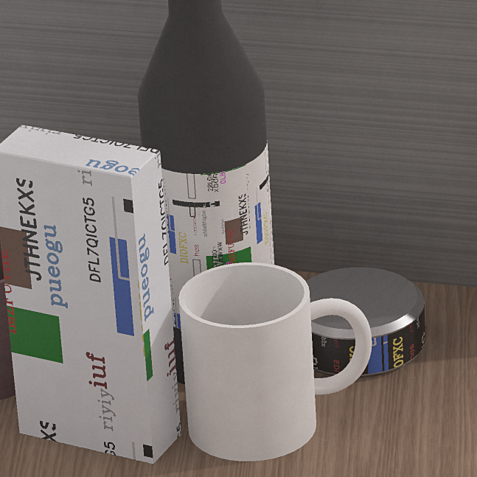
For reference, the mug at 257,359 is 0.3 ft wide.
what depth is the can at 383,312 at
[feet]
Depth: 5.7 ft.
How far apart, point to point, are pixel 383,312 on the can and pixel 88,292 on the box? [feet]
It comes to 0.6 ft.
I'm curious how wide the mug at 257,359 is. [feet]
That's given as 0.3 ft.
